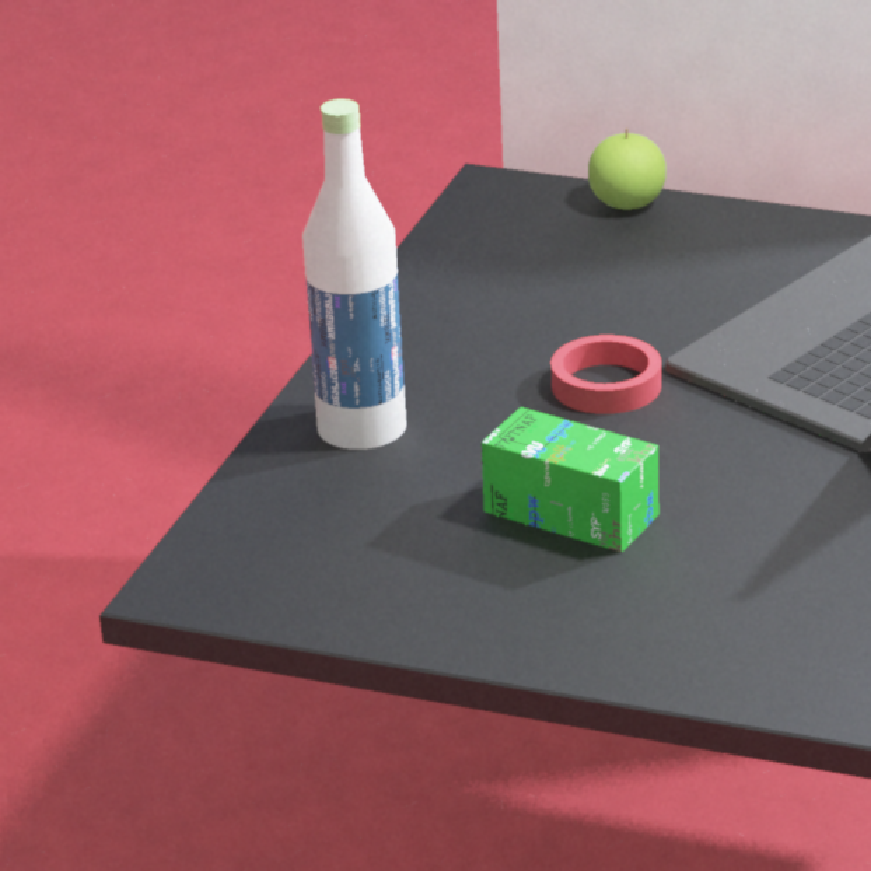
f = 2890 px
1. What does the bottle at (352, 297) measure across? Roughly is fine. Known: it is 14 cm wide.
14 cm
